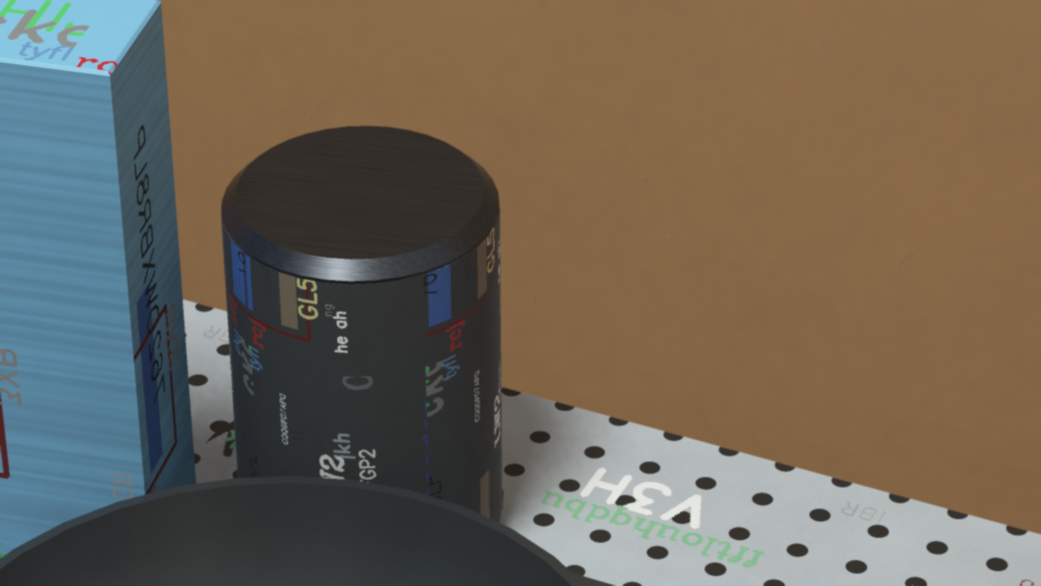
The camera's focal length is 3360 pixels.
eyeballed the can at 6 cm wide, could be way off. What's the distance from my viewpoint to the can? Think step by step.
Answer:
True span: about 7.3 cm
Endpoints: (228, 325), (500, 323)
Span in pixels = sqrt((500 - 228)^2 + (325 - 323)^2) = 272 px
Depth = focal length * true span / span in pixels = 3360 * 7.3 / 272 = 90.2 cm
